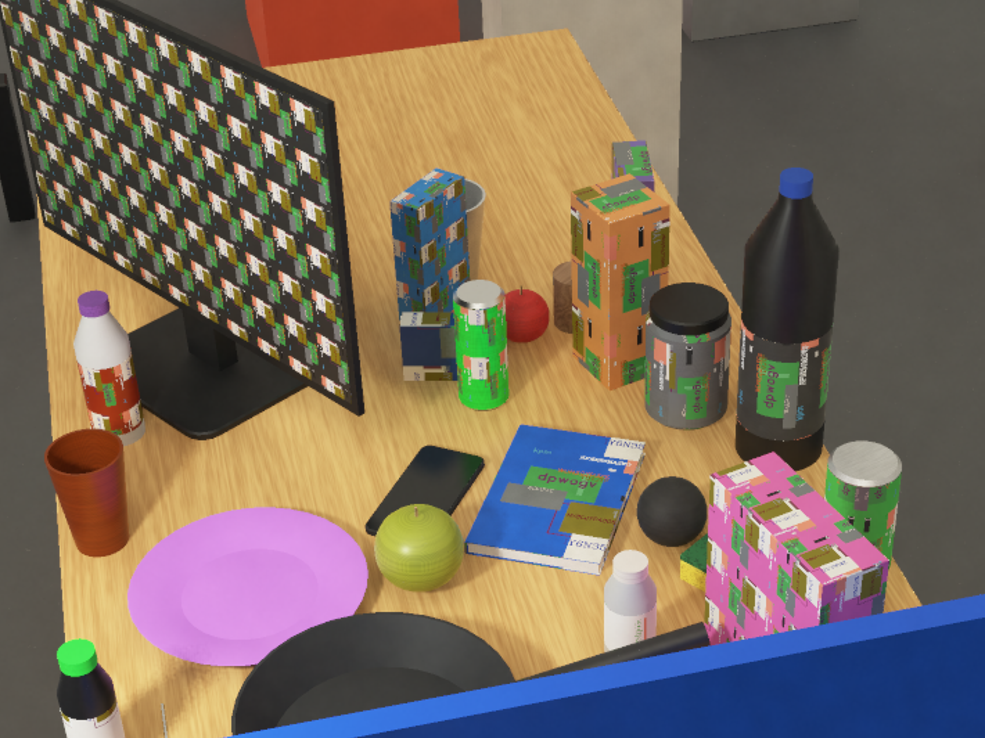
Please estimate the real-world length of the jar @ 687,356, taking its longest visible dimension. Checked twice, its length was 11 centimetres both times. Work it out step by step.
Physical size ≈ 11.0 cm, as given
Answer: 11.0 cm
